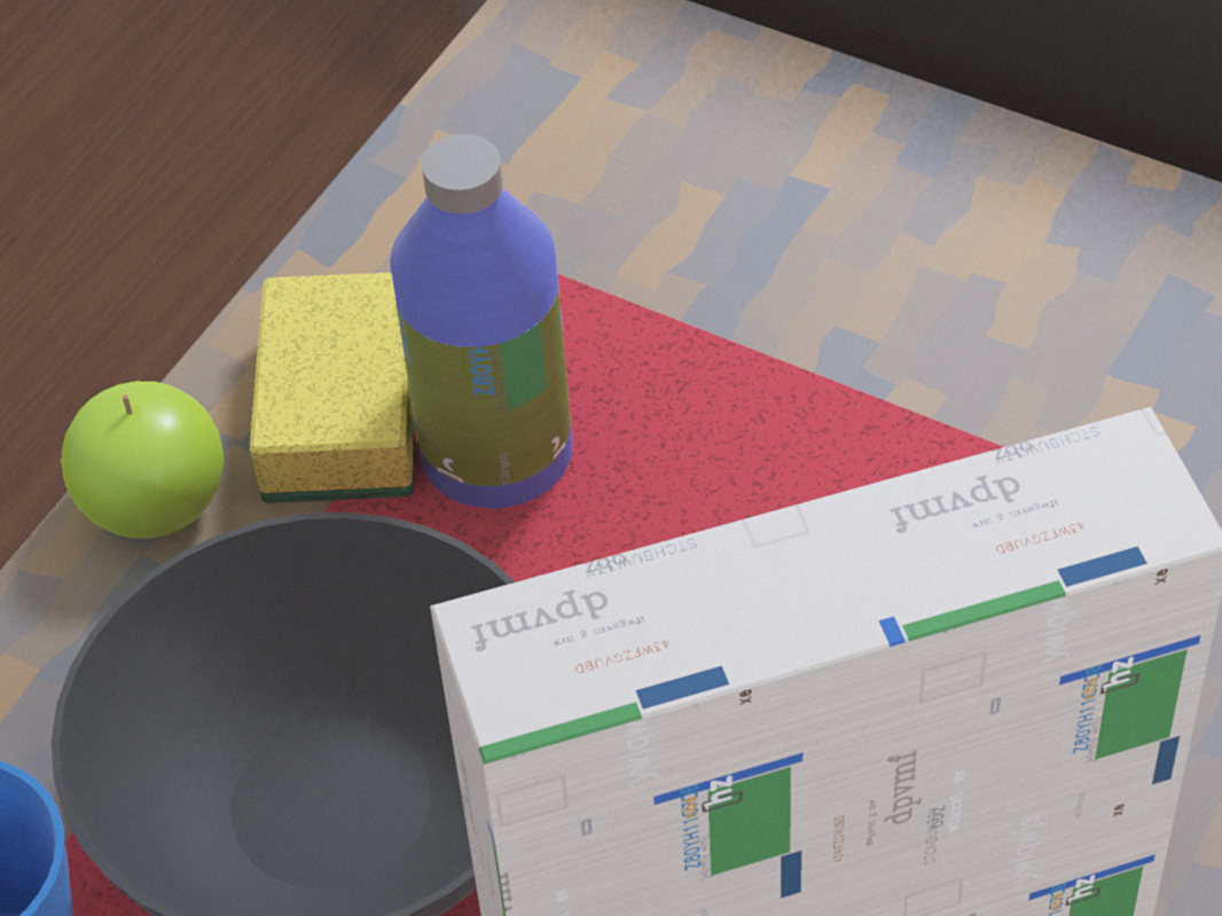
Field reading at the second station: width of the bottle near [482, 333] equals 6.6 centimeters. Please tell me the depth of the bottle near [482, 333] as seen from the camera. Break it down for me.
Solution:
Physical size ≈ 6.6 cm (your figure)
Edge pixels: (400, 328), (560, 313)
Apparent size = sqrt((560 - 400)^2 + (328 - 313)^2) = 161 px
Focal length ≈ 2730 px
Depth = focal length * physical size / apparent size = 2730 * 6.6 / 161 = 111.9 cm
